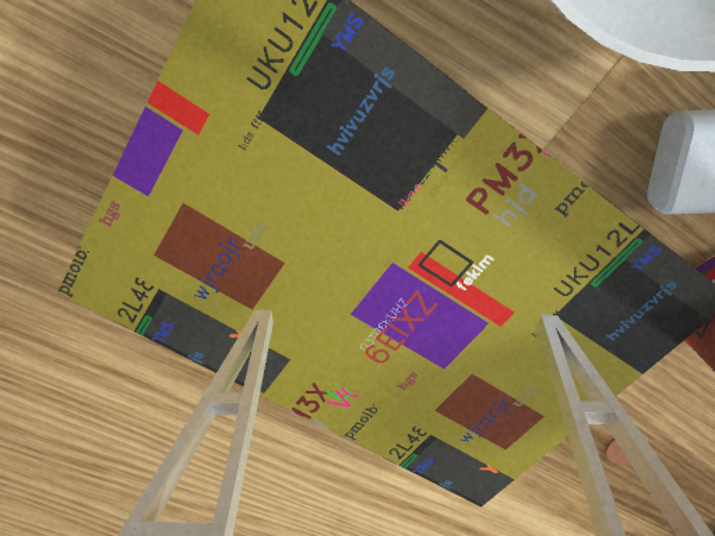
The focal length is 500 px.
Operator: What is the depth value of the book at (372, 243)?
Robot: approx. 18.9 cm
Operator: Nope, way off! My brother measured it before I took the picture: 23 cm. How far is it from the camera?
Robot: 23 cm
